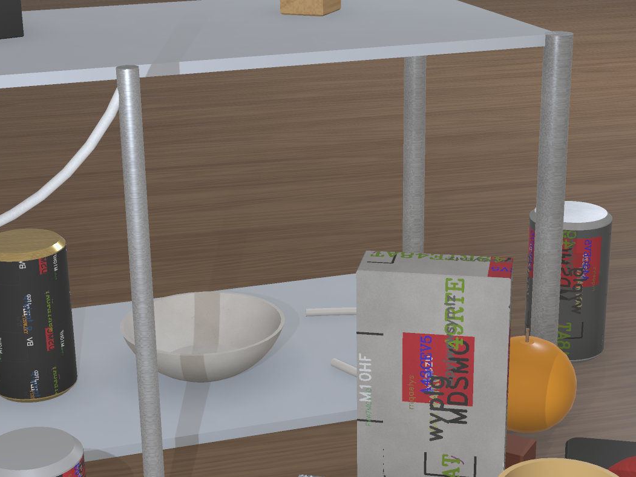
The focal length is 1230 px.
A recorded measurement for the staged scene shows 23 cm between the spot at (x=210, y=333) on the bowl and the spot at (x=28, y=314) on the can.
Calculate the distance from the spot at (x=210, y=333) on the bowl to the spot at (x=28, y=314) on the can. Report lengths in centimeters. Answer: 23 cm
